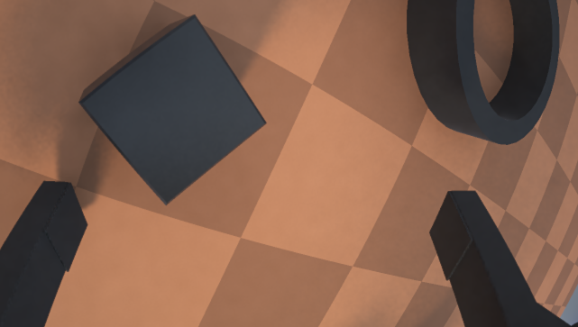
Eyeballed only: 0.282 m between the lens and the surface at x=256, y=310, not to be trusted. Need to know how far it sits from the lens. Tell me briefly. The z-distance from the camera to the surface at x=256, y=310 is 0.137 m.
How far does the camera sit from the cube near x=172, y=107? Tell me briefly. Along the camera's viewing axis, the cube near x=172, y=107 is 0.074 m out.
